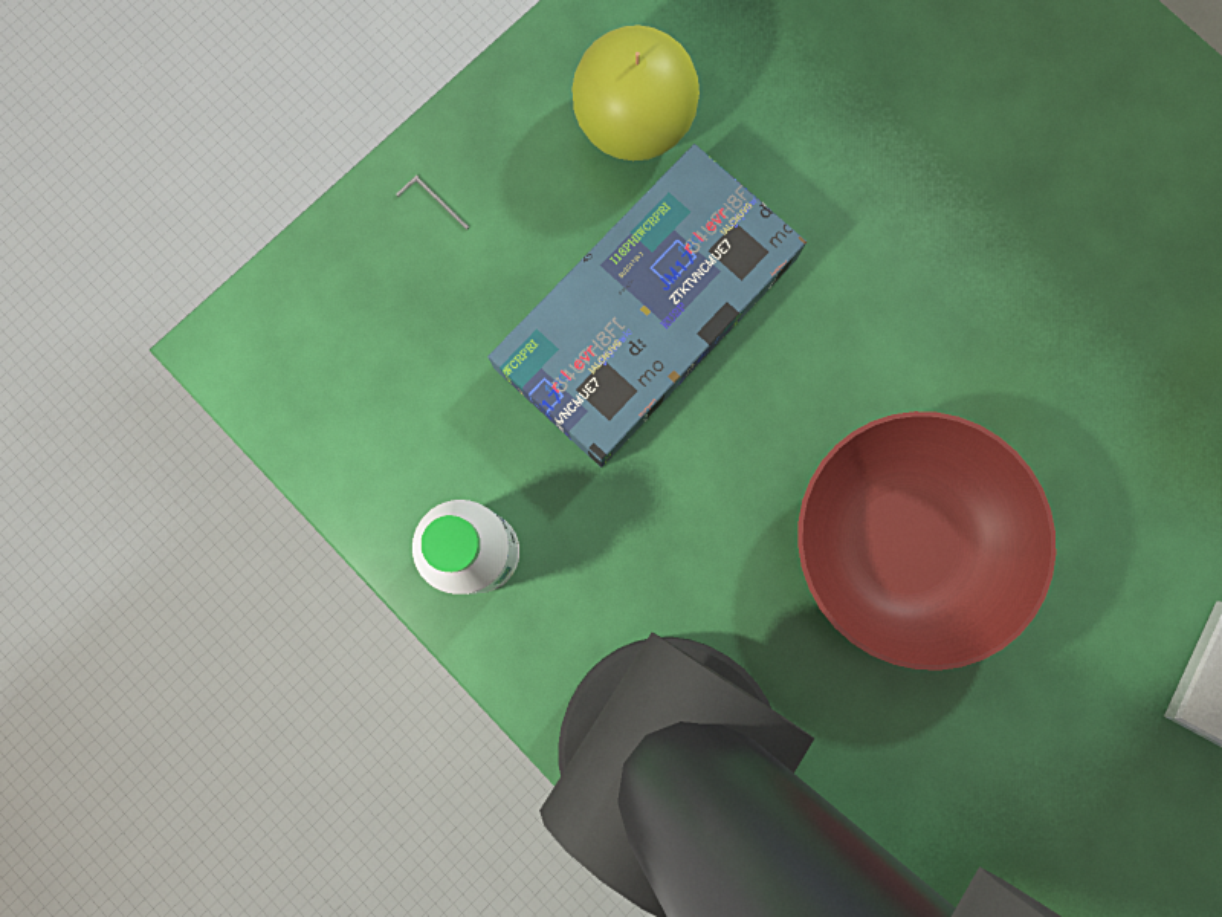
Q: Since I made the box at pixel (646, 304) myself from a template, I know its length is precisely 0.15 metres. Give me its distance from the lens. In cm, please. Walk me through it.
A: True size = 15.0 cm (given)
Edges: (543, 413), (751, 192)
Size in pixels = sqrt((751 - 543)**2 + (413 - 192)**2) = 303 px
Focal length ~ 970 px
Distance from the camera = focal length * true size / size in pixels = 970 * 15.0 / 303 = 48.0 cm
